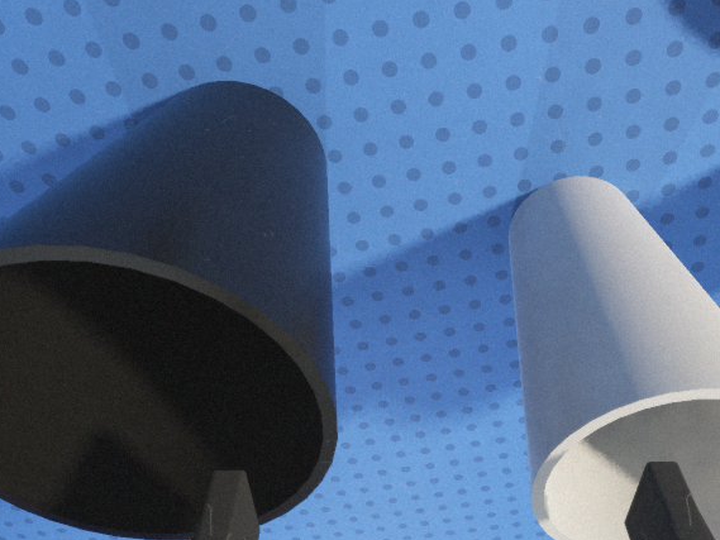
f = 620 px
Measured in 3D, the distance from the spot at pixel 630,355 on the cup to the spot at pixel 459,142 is 10 centimeters.
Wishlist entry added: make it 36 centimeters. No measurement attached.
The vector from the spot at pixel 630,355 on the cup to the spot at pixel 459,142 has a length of 10 centimeters.
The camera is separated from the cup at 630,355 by 13 centimeters.
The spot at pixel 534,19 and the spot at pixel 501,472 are 22 centimeters apart.
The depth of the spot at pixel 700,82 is 19 centimeters.
